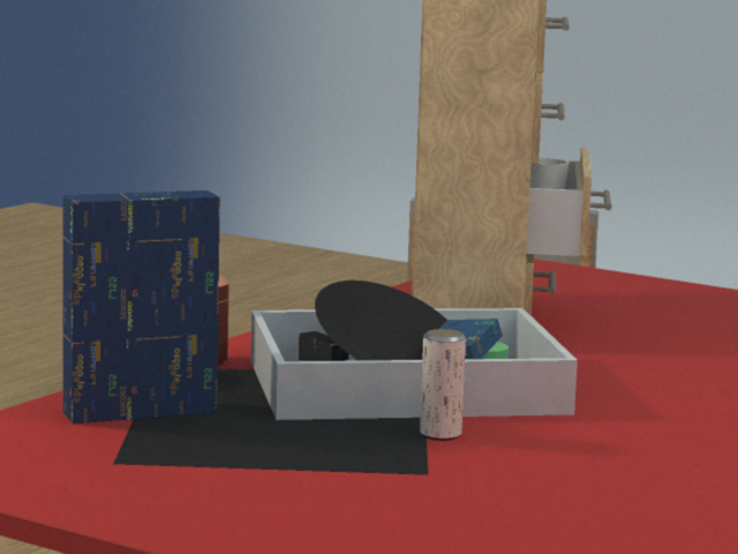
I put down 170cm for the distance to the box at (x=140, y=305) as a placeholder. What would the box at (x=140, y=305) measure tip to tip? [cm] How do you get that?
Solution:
Depth: about 254.6 cm
Edge pixels: (141, 193), (141, 418)
Span in pixels = 418 - 193 = 225 px
Focal length: about 1990 px
Actual span = depth * span in pixels / focal length = 254.6 * 225 / 1990 = 28.8 cm
